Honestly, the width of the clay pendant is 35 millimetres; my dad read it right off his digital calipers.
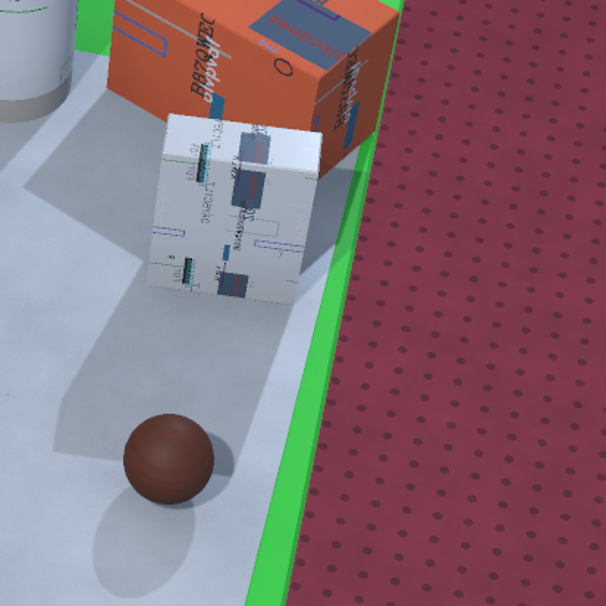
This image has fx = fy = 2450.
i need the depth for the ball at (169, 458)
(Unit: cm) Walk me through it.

Actual span: about 3.9 cm
Endpoints: (123, 459), (213, 459)
Span in pixels = 213 - 123 = 90 px
Distance from the camera = focal length * actual span / span in pixels = 2450 * 3.9 / 90 = 106.2 cm
